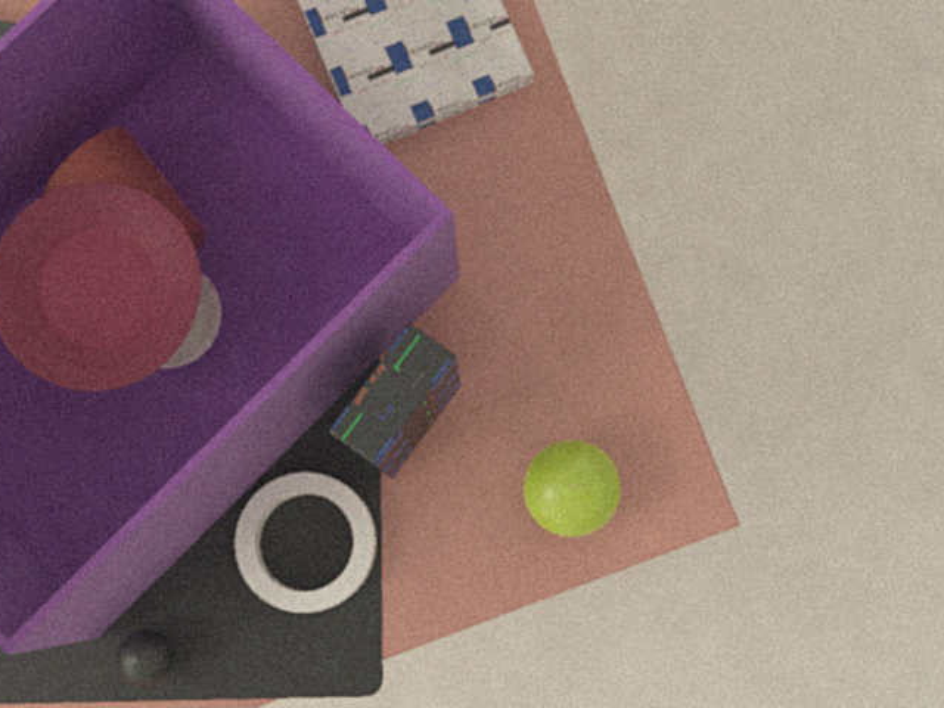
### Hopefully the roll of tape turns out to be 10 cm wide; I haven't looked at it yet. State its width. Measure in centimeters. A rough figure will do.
Around 11 cm

